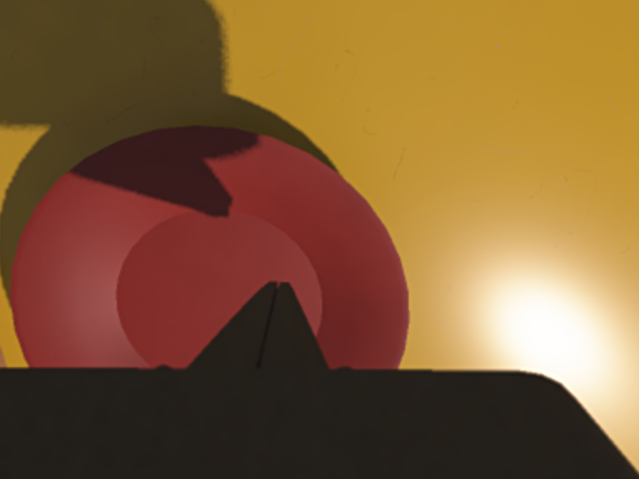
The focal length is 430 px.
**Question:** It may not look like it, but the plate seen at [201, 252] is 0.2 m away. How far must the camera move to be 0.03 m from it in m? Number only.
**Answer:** 0.17

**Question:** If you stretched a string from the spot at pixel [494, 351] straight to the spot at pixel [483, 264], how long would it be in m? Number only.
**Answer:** 0.05

